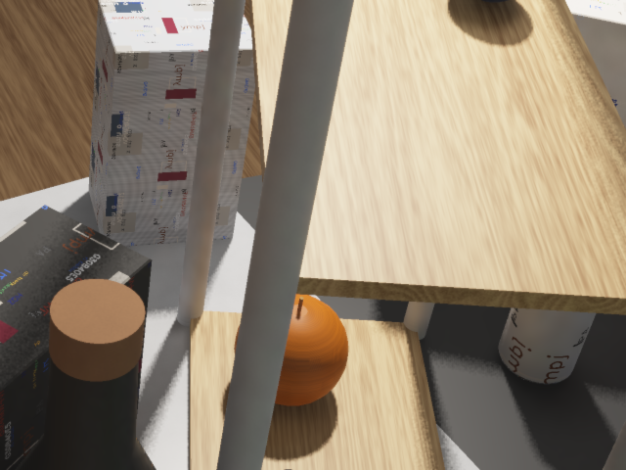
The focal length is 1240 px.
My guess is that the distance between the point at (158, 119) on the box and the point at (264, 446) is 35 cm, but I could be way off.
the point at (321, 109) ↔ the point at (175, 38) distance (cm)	45
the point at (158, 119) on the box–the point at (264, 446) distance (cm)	39.3
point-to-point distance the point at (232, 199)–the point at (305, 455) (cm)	21.3
